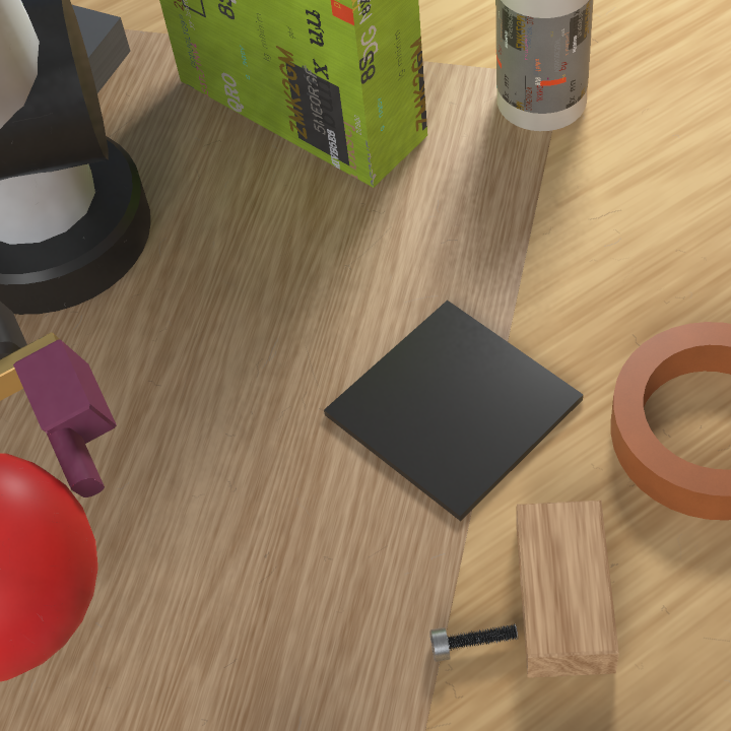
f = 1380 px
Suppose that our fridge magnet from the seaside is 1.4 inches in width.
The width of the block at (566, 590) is 1.6 inches.
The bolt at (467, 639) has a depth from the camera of 25.5 inches.
